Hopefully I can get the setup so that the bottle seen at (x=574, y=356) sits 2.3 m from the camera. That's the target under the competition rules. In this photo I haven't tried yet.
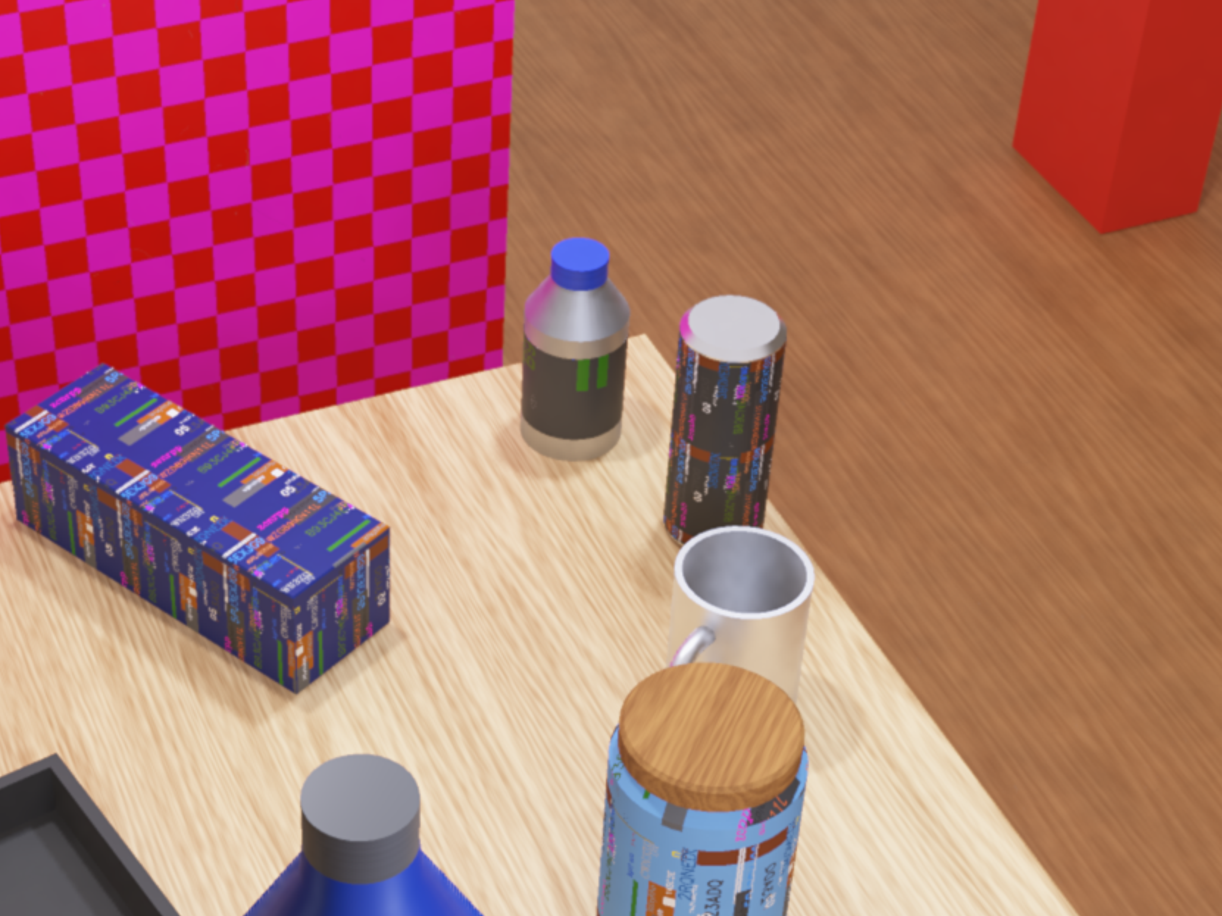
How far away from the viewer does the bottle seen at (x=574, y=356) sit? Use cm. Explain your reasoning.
Physical size ≈ 12.4 cm
Edge pixels: (570, 461), (580, 239)
Size in pixels = √((580 − 570)² + (461 − 239)²) = 222 px
Focal length ≈ 2650 px
Distance = focal length × physical size / size in pixels = 2650 × 12.4 / 222 = 148.0 cm
